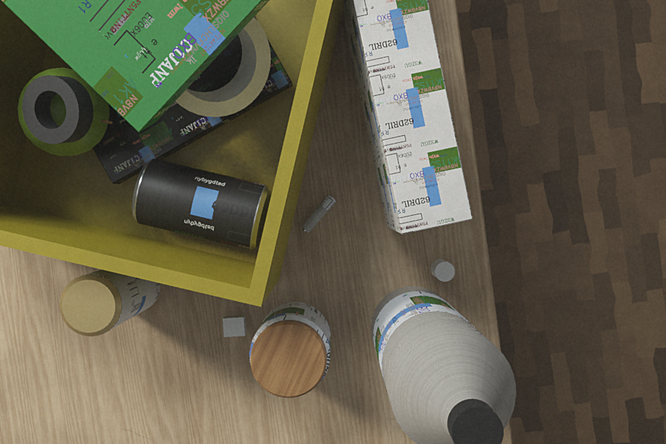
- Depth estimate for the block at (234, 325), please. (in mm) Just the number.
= 674
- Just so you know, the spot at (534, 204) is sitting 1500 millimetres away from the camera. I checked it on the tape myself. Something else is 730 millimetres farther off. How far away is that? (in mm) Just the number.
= 2230
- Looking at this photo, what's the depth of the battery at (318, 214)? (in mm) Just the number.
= 689
